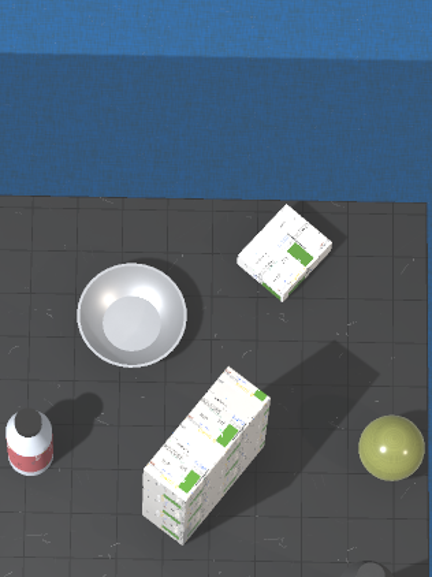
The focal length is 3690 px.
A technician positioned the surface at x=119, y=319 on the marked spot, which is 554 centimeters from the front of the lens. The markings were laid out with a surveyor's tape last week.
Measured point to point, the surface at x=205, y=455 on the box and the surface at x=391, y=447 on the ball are 32 centimeters apart.
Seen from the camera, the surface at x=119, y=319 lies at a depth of 554 centimeters.
